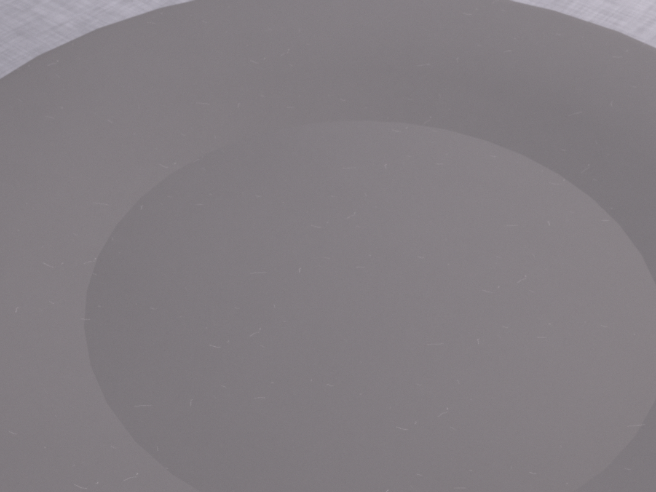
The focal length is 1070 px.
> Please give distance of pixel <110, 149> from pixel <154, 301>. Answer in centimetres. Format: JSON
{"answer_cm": 6.1}
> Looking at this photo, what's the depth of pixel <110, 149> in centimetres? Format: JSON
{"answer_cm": 32.1}
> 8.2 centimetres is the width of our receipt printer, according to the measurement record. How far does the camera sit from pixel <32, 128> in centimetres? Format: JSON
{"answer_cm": 31.6}
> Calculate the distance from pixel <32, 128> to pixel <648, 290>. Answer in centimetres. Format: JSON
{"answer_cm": 18.2}
